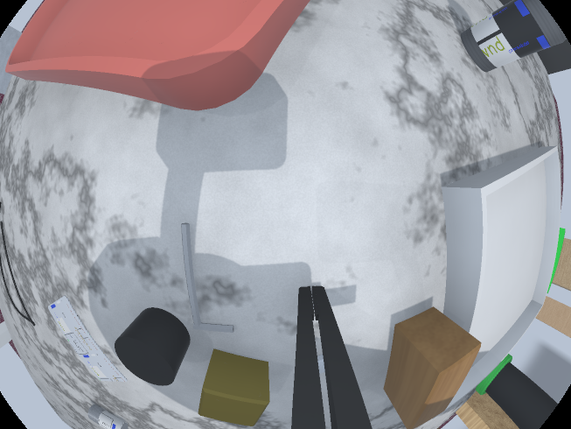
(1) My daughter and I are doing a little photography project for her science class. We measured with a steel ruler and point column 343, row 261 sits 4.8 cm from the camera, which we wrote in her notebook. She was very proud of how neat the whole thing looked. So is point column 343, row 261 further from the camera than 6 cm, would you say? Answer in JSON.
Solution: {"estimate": false}
